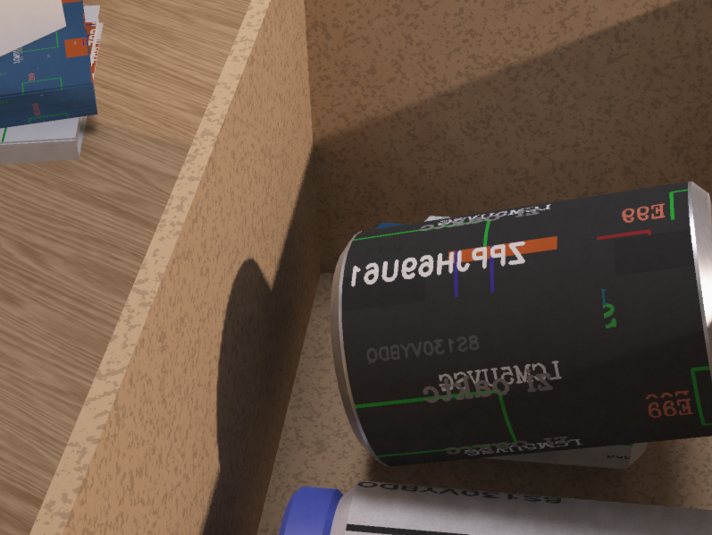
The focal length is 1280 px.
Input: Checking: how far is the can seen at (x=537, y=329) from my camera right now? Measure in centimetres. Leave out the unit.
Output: 35
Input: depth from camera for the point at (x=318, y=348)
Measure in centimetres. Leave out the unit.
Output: 54.1
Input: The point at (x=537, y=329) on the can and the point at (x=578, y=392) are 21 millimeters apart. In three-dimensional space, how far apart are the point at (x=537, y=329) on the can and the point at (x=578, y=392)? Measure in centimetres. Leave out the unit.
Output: 2.1
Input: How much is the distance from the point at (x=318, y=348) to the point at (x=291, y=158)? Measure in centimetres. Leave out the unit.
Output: 9.4
